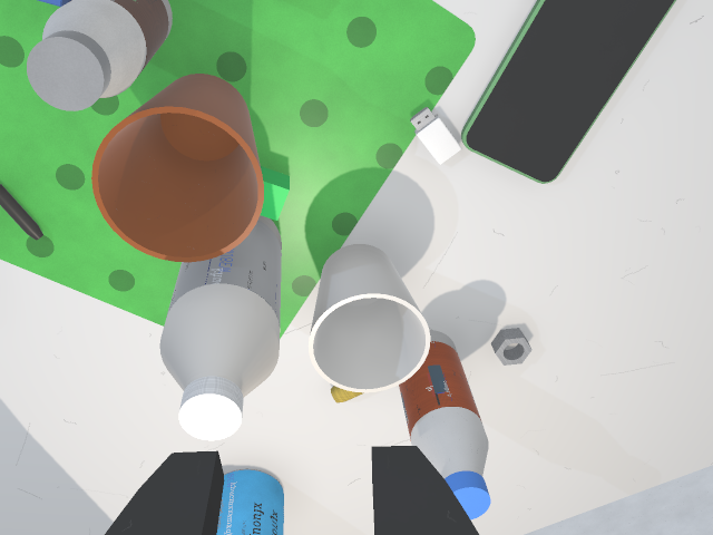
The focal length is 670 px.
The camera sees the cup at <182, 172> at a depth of 41.9 cm.
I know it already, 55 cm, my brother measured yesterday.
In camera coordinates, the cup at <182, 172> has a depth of 55 cm.
